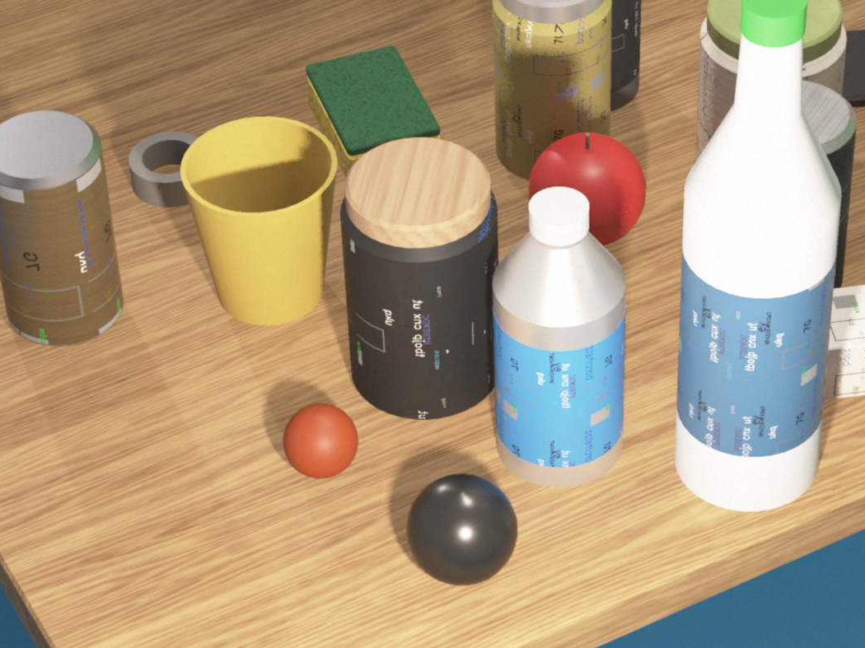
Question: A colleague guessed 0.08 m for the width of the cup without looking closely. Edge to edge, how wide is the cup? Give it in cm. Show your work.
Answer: Distance ≈ 155.4 cm
Edge pixels: (192, 212), (329, 228)
Span in the image = sqrt((329 - 192)^2 + (228 - 212)^2) = 138 px
Focal length ≈ 2840 px
Physical span = distance * span in the image / focal length = 155.4 * 138 / 2840 = 7.6 cm
